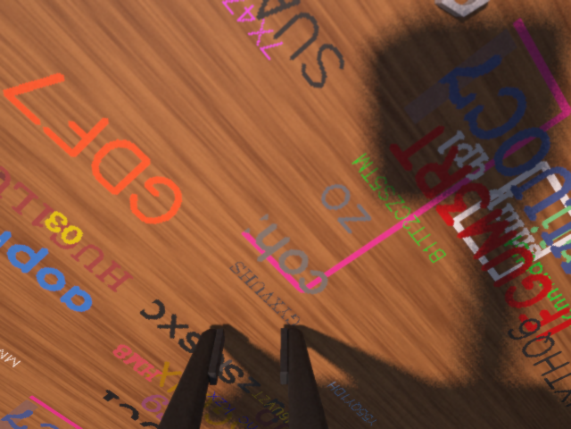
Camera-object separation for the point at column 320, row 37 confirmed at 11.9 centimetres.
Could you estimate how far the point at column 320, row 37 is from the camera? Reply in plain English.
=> The distance from the camera to the point at column 320, row 37 is 11.9 centimetres.
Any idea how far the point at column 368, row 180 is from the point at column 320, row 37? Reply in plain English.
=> Going straight from the point at column 368, row 180 to the point at column 320, row 37 covers 4.7 centimetres.
